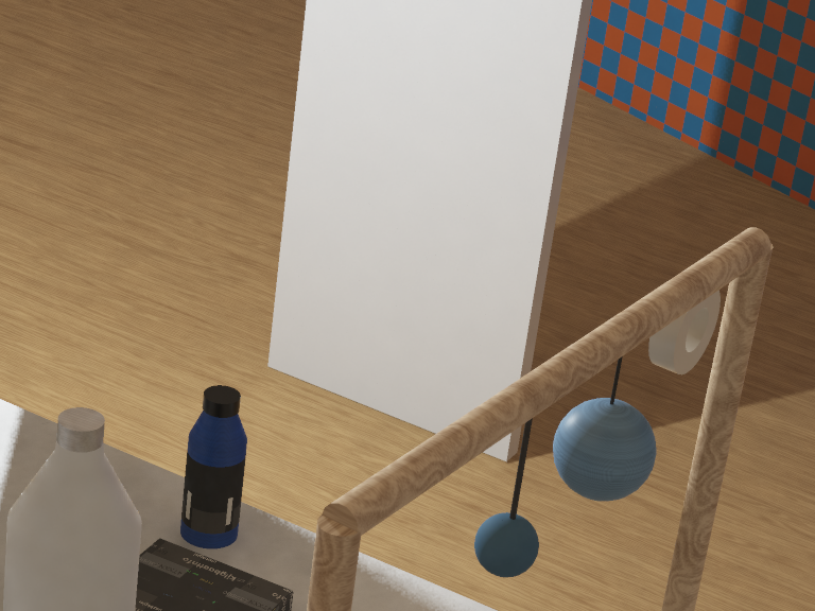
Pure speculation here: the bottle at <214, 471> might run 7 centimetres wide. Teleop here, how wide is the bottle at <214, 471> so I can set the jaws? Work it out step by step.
Distance ~ 200.0 cm
Endpoints: (186, 464), (243, 469)
Size in pixels = sqrt((243 - 186)**2 + (469 - 464)**2) = 57 px
Focal length ~ 2460 px
Physical size = distance * size in pixels / focal length = 200.0 * 57 / 2460 = 4.6 cm
